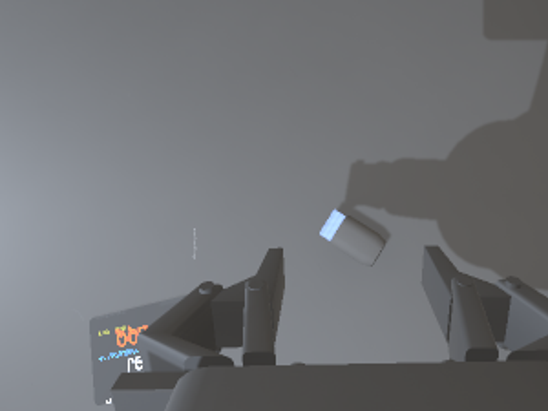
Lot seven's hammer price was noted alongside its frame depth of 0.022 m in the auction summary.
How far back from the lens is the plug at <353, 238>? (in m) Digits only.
0.22
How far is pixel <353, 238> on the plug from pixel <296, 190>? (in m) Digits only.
0.052
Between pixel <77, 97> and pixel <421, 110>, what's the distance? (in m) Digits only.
0.263
